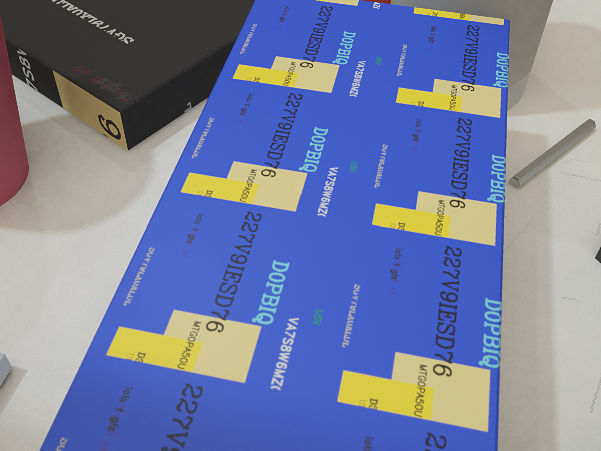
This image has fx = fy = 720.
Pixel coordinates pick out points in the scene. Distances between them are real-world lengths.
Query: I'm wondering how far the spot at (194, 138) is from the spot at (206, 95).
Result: 0.11 m
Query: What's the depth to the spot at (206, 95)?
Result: 0.319 m
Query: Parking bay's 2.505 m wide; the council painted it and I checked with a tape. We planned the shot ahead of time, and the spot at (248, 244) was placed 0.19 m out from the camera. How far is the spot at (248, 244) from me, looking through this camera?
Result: 0.19 m
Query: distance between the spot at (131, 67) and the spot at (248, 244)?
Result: 0.147 m
